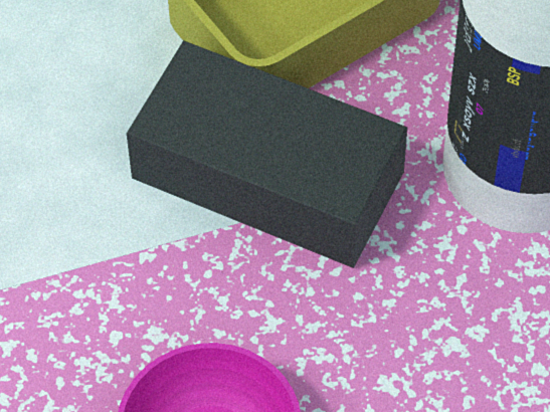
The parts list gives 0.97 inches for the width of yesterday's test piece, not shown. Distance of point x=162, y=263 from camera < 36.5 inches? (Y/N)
N.

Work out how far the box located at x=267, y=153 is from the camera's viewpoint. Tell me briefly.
Around 44 inches.

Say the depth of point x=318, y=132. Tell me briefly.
It's 44.3 inches away.

